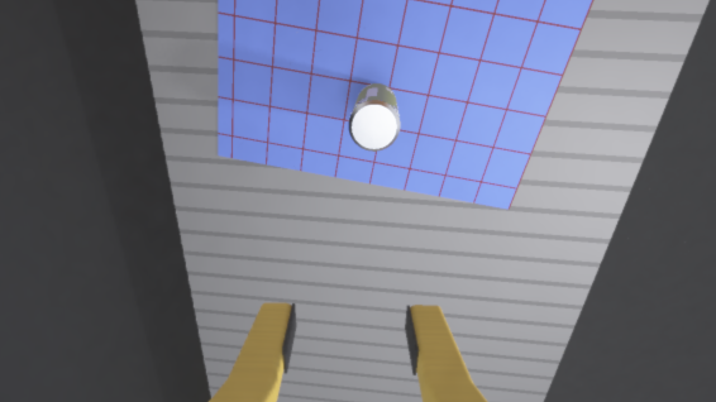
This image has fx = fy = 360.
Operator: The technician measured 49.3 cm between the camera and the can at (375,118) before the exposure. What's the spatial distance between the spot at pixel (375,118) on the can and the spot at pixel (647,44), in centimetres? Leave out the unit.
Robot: 47.7
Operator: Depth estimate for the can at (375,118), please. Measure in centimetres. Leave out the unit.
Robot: 49.3
